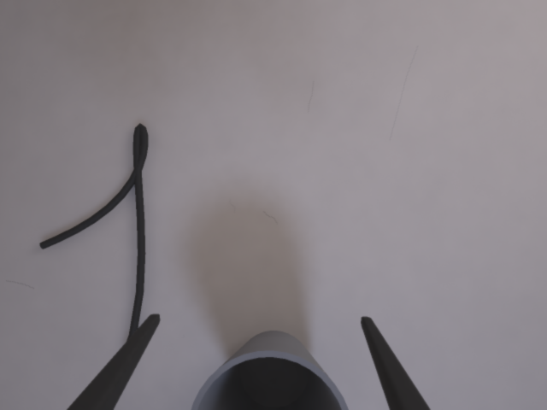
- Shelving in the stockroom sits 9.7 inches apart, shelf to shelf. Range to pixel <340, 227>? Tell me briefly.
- The range from the camera to pixel <340, 227> is 11 inches.
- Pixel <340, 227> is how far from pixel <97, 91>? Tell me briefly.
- The direct distance between pixel <97, 91> and pixel <340, 227> works out to 8.7 inches.
